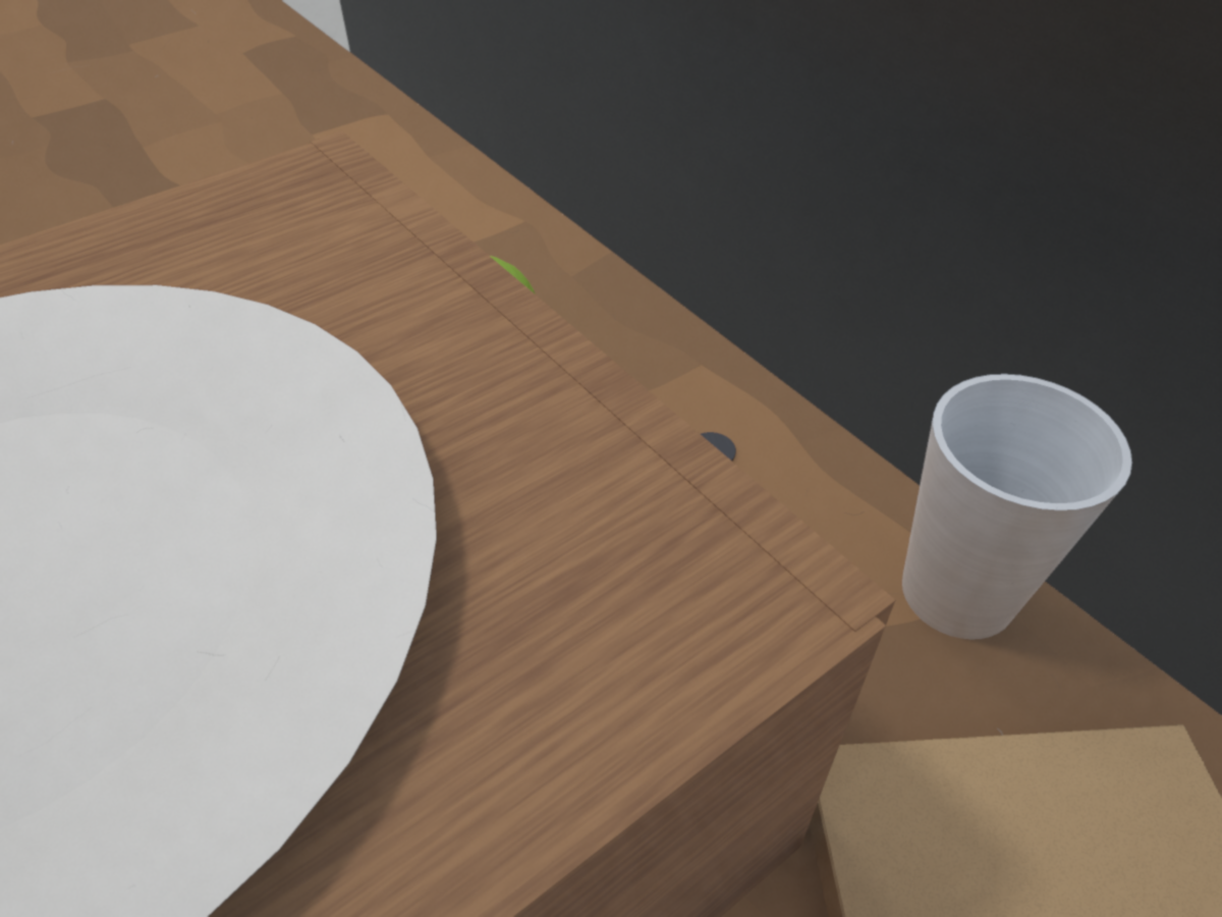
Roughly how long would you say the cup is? 11.2cm
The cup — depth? 34.5cm
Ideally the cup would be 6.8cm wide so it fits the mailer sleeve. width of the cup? 6.7cm
